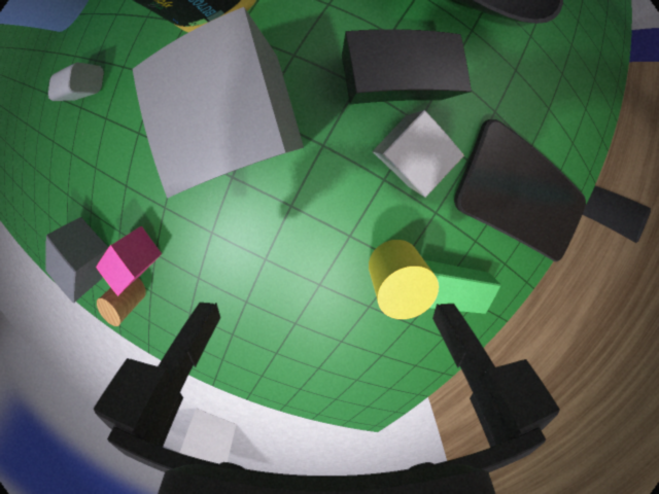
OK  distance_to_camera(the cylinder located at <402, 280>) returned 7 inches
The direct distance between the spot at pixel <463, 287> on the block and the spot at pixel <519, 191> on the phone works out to 4 inches.
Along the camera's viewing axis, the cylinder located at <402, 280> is 7 inches out.
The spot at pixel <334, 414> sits 13 inches from the camera.
